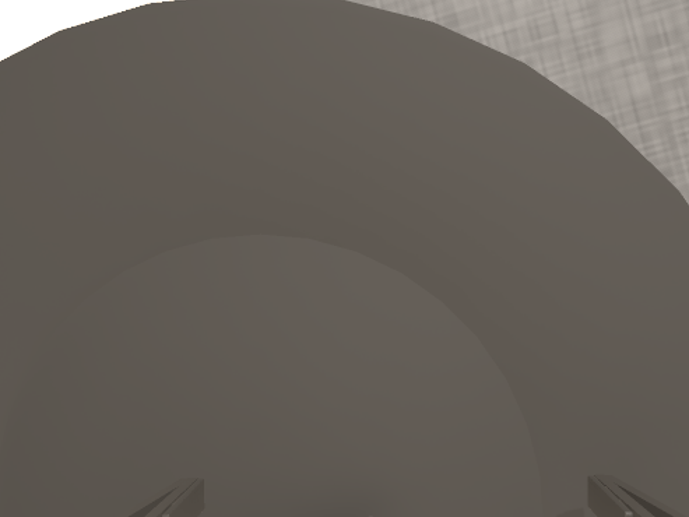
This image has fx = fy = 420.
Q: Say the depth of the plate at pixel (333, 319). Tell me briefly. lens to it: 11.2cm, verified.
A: Depth: 11.2cm.
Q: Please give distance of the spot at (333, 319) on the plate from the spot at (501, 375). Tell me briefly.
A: Straight line: 4.7cm.
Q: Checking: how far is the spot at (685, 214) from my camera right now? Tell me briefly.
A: 8.9cm.
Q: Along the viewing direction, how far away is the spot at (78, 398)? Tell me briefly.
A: Depth: 12.1cm.
